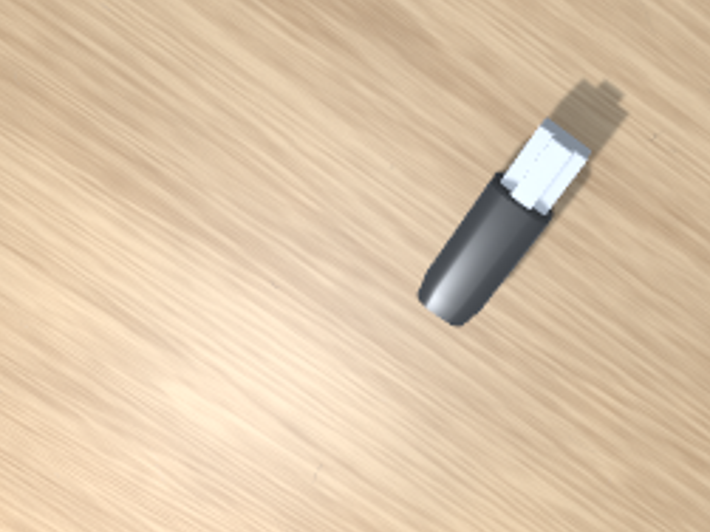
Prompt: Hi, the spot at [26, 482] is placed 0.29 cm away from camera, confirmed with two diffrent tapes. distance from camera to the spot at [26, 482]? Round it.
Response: Roughly 0.29 metres. The 0.29 cm figure must have the wrong number or unit.

